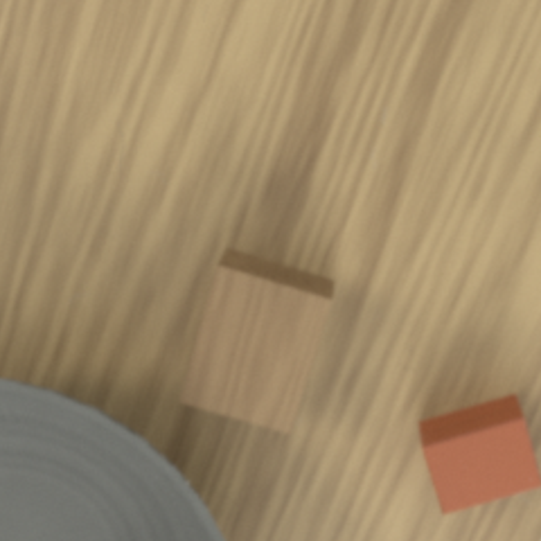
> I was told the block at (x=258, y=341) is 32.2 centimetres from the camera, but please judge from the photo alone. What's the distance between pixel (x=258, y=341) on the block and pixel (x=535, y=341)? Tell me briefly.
About 9.7 centimetres, straight-line.
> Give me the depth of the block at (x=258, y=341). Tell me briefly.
37.6 centimetres or so.
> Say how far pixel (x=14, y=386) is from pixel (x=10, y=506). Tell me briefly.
I get 7.7 centimetres.
